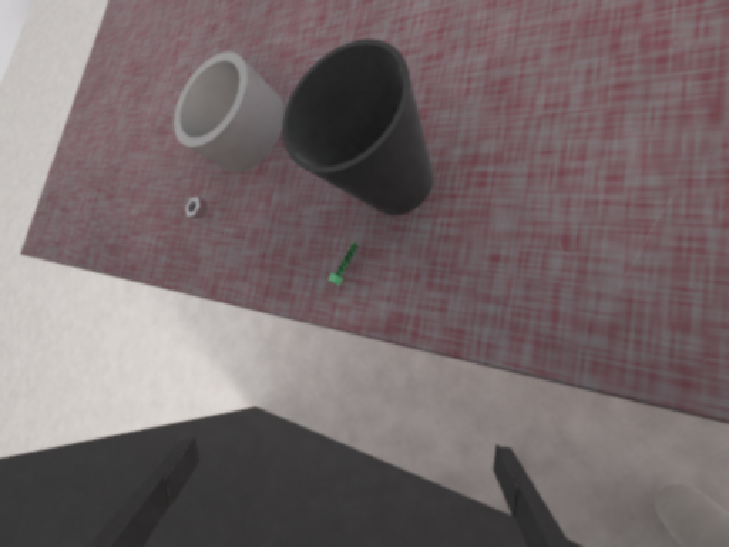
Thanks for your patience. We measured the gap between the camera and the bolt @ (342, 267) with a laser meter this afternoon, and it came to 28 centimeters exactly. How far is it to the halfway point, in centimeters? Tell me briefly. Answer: That comes to 14 centimetres.
